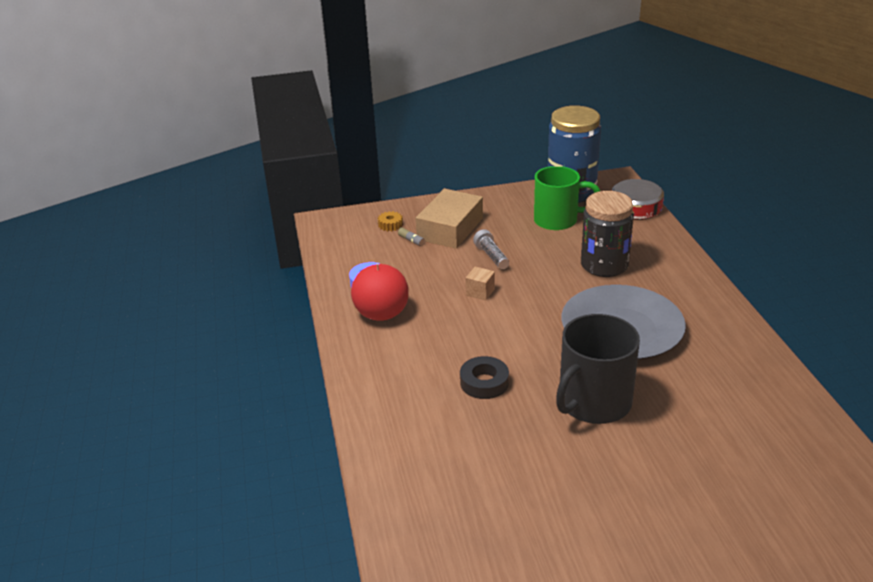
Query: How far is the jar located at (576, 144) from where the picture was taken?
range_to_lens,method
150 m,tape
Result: That 150 m doesn't fit this picture. I'd estimate 146 cm.
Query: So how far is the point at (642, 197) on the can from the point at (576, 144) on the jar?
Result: 14 cm
